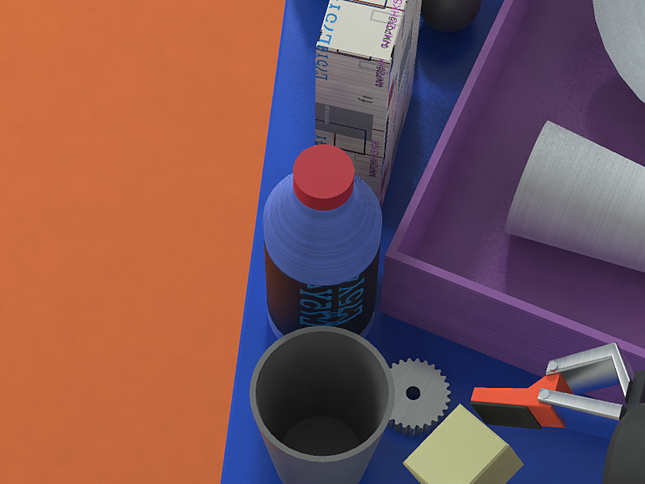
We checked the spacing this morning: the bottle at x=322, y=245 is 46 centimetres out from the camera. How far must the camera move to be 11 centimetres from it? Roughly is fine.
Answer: 35 centimetres
